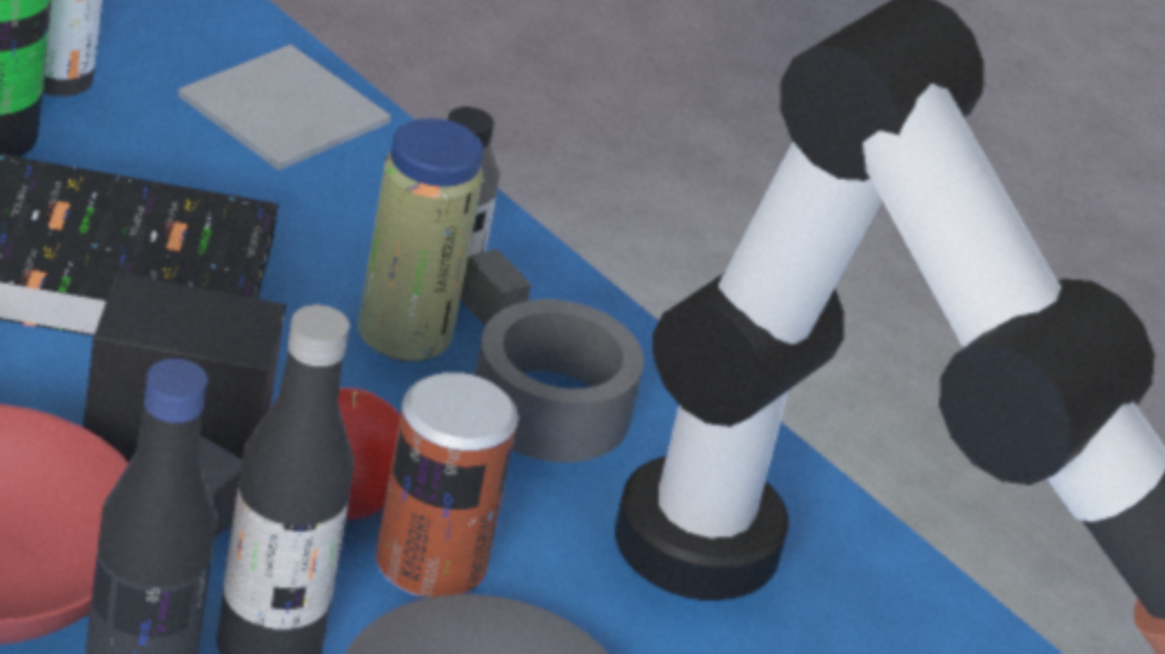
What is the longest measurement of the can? 0.13 m
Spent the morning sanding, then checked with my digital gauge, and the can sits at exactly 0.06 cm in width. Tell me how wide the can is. It looks closer to 0.06 m, so I'd double-check that 0.06 cm.
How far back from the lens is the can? 1.86 m
